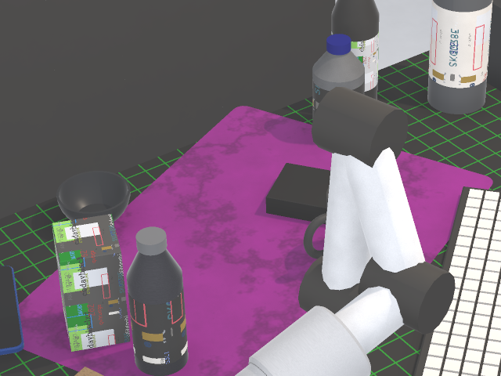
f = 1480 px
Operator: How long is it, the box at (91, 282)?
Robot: My estimate is 0.14 m.
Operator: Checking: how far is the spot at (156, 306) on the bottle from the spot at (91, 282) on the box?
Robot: approx 0.08 m
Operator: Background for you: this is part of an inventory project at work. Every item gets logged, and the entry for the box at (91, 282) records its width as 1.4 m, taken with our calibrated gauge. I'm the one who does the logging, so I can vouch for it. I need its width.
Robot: It looks closer to 0.06 m, so I'd double-check that 1.4 m.
